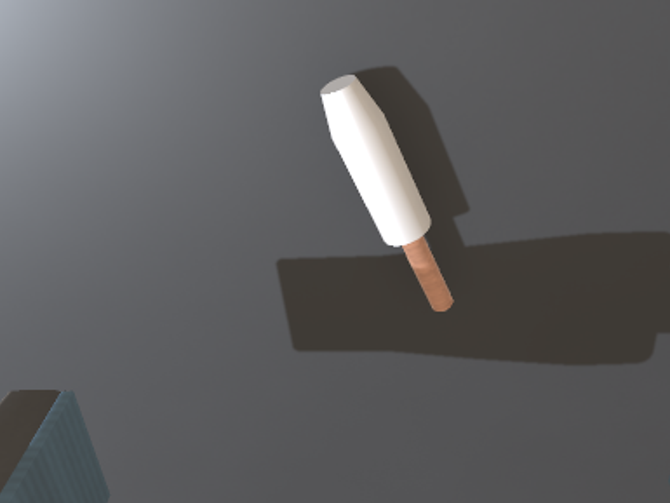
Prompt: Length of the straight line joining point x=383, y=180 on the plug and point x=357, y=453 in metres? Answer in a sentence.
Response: I get 0.075 m.

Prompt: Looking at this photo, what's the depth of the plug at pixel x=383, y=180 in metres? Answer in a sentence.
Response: That's 0.091 m.

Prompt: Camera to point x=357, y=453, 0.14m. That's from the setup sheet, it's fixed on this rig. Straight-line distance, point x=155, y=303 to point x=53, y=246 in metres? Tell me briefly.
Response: Straight line: 0.02 m.

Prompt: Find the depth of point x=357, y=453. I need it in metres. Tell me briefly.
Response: 0.14 m, going by the figure you gave.

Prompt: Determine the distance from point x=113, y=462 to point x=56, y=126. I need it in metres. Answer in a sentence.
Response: I get 0.08 m.

